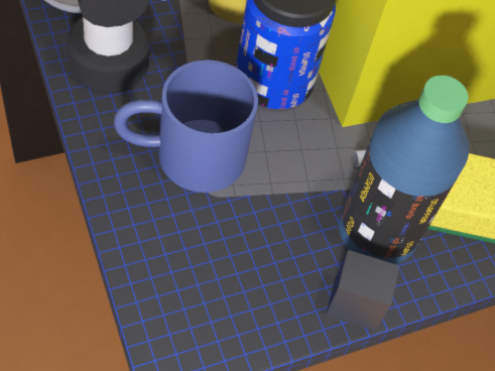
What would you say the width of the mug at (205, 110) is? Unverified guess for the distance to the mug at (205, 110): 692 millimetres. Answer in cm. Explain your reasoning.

Distance from the camera ≈ 69.0 cm
Edge pixels: (163, 88), (245, 159)
Apparent size = √((245 − 163)² + (159 − 88)²) = 108 px
Focal length ≈ 870 px
True size = distance from the camera × apparent size ÷ focal length = 69.0 × 108 ÷ 870 = 8.6 cm
